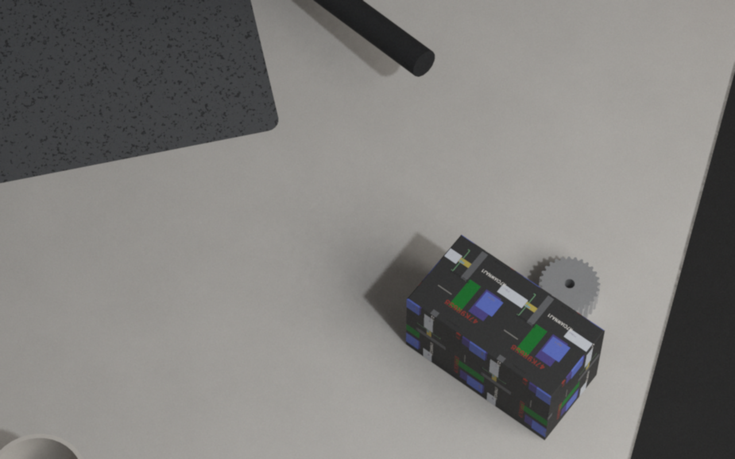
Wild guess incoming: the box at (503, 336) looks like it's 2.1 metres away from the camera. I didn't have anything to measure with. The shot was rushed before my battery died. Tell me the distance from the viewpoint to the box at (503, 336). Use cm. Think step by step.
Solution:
Physical span ~ 13.8 cm
Endpoints: (422, 280), (583, 391)
Span in the image = sqrt((583 - 422)**2 + (391 - 280)**2) = 196 px
Focal length ~ 2370 px
Distance = focal length * physical span / span in the image = 2370 * 13.8 / 196 = 166.9 cm
